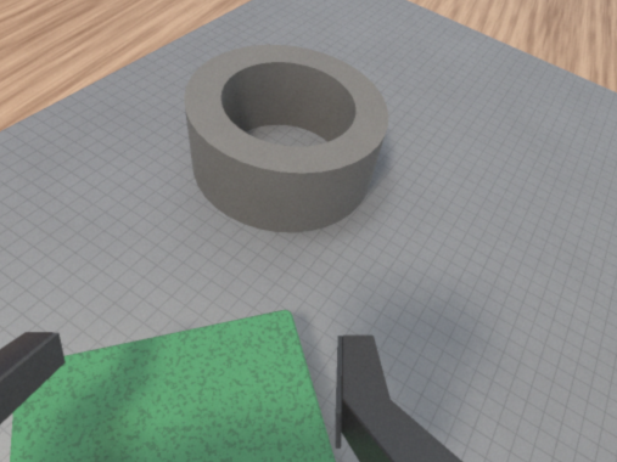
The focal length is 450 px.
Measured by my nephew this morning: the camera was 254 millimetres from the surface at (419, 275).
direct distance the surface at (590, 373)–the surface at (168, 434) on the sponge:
208 millimetres
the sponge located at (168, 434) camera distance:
161 millimetres
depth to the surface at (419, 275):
254 millimetres
